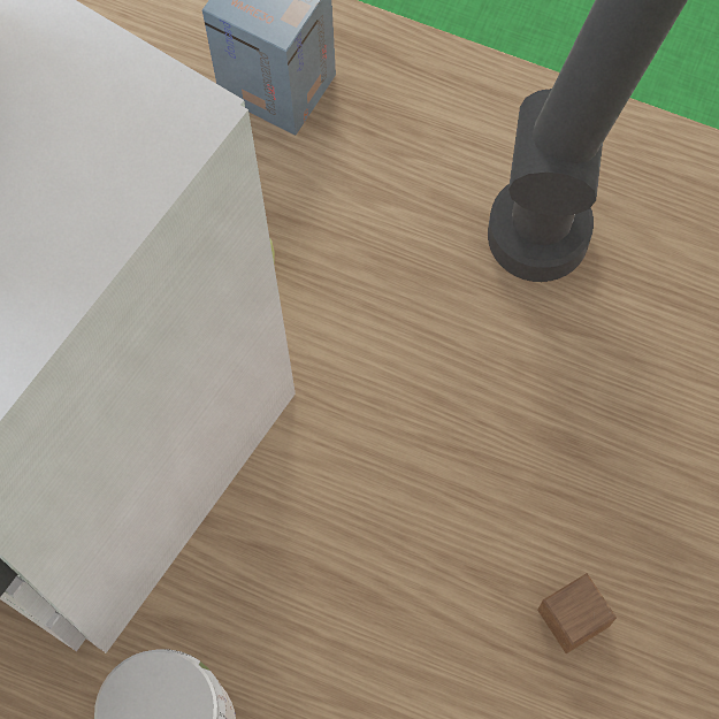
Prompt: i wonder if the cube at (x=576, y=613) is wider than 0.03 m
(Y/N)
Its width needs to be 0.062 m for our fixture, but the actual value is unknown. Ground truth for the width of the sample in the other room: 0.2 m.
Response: Y

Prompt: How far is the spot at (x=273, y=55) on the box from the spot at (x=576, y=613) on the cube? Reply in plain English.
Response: Close to 0.482 m.

